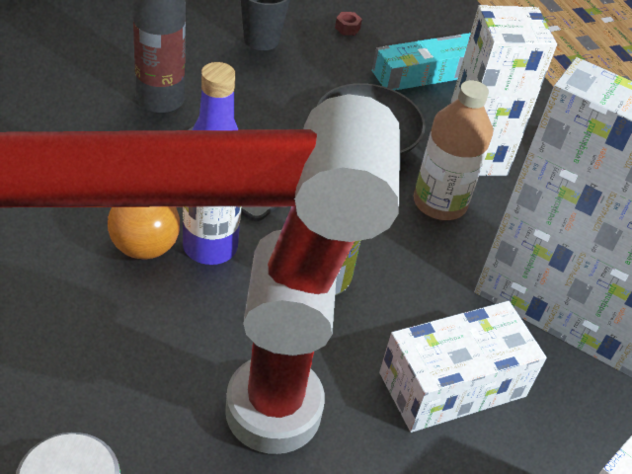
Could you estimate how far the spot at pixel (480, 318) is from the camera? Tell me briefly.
The camera is 0.872 m from the spot at pixel (480, 318).
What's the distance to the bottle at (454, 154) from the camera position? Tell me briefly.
It's 0.98 m away.
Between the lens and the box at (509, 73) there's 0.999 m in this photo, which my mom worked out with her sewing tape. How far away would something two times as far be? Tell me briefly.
That comes to 1.998 m.
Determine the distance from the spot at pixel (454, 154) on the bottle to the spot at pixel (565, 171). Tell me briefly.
Straight line: 0.177 m.
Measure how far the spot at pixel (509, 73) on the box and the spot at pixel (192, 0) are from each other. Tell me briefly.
I get 0.513 m.
